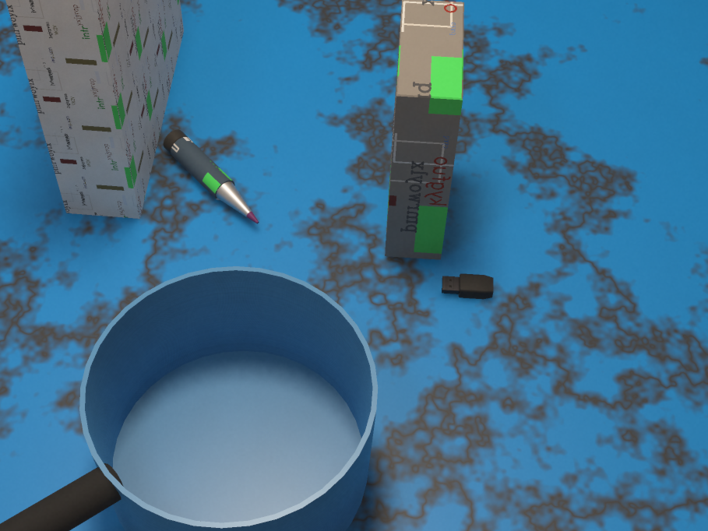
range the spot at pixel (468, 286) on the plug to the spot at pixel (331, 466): 165 millimetres
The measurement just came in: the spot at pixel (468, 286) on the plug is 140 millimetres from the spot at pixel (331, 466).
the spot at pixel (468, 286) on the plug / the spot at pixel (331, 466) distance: 140 millimetres
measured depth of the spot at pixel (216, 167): 746 millimetres
